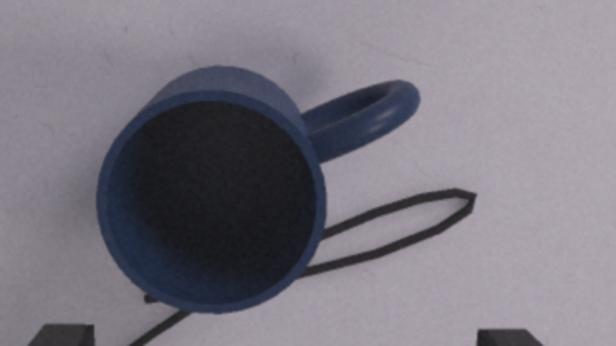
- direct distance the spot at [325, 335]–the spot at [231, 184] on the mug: 7.1 cm
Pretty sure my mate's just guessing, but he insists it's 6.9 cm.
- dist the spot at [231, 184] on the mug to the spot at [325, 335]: 7.1 cm
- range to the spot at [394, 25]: 31.1 cm
